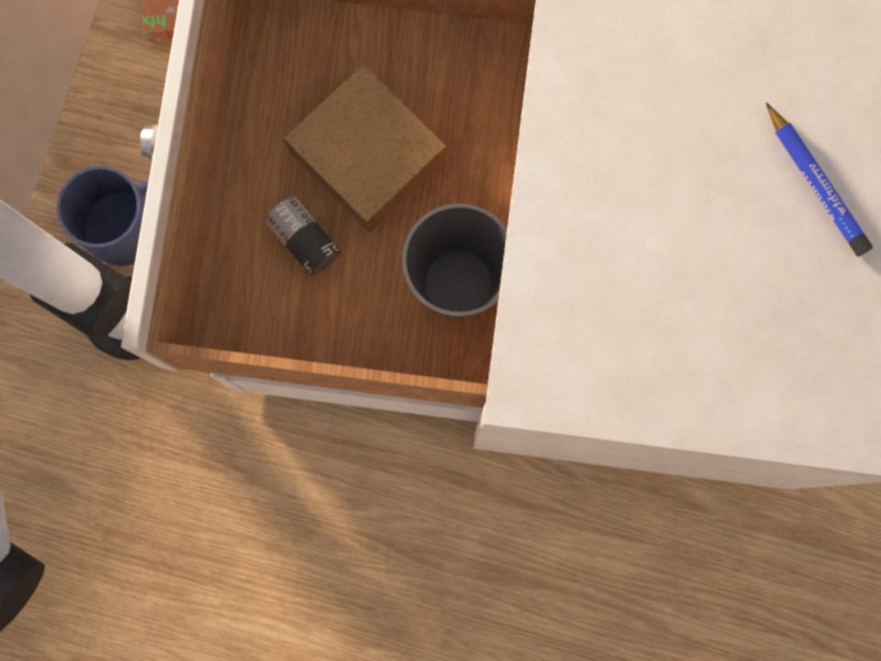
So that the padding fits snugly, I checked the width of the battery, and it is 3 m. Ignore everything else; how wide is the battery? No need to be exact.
That 3 m doesn't fit this picture. I'd estimate 3 centimeters.
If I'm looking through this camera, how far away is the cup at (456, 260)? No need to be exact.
Approximately 105 centimeters
